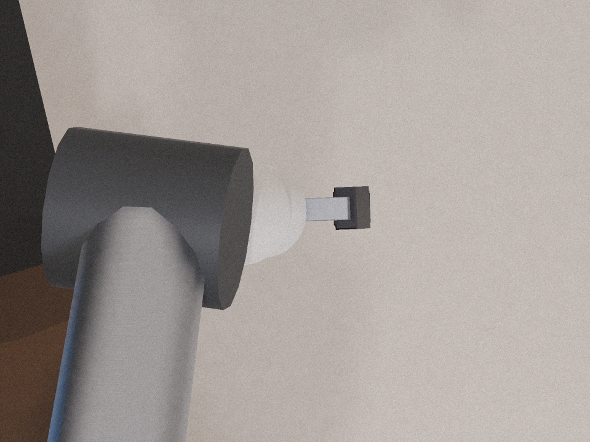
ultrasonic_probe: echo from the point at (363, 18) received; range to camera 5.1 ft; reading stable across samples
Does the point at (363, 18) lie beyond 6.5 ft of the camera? nope
